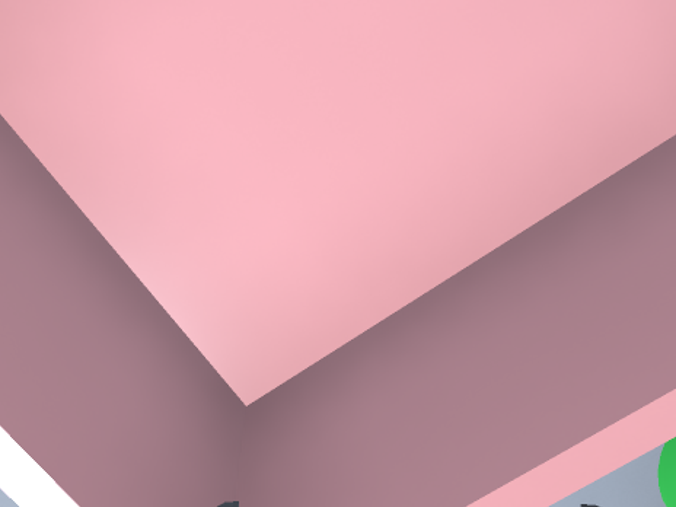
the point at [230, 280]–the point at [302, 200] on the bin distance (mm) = 29
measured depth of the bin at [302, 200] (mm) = 174
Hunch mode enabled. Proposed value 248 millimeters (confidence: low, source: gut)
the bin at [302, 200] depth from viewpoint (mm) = 174
